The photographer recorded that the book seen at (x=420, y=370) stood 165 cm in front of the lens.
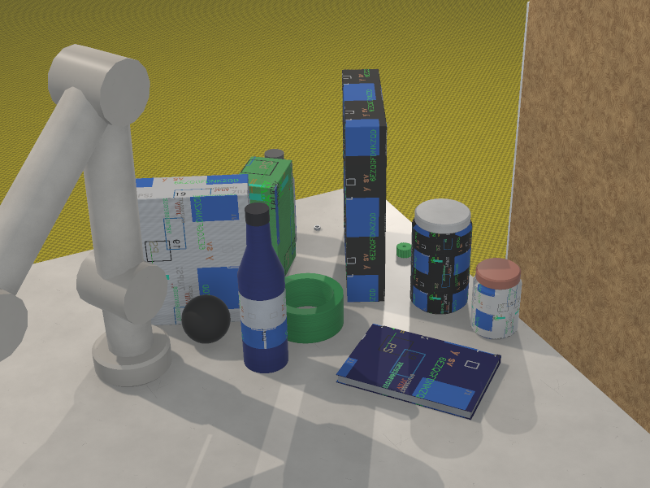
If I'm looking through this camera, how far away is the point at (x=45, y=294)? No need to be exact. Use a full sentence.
In camera coordinates, the point at (x=45, y=294) has a depth of 189 cm.
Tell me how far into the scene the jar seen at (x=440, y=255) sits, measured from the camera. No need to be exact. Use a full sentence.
Seen from the camera, the jar seen at (x=440, y=255) lies at a depth of 174 cm.
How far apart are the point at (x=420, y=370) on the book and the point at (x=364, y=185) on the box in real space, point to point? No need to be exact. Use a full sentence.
From the point at (x=420, y=370) on the book to the point at (x=364, y=185) on the box it is 33 cm.
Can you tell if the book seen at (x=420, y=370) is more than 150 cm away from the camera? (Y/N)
Y
